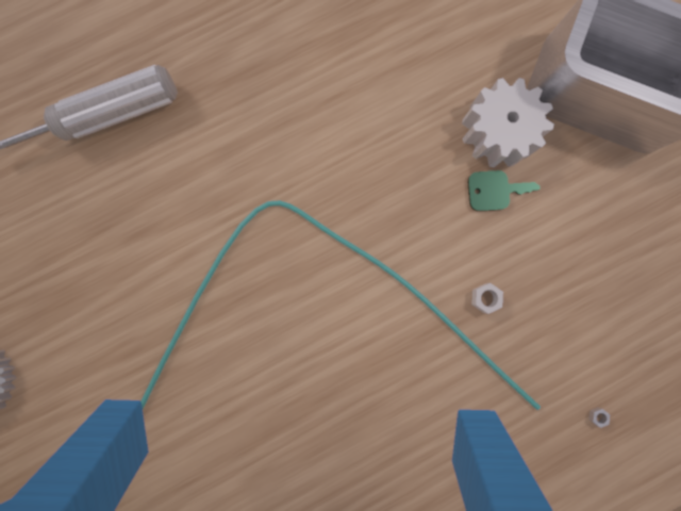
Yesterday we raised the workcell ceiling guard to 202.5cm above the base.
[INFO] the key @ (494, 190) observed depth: 28.5cm.
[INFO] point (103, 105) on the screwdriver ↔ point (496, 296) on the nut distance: 26.2cm.
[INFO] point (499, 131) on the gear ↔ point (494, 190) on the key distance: 3.6cm.
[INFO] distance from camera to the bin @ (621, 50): 28.5cm.
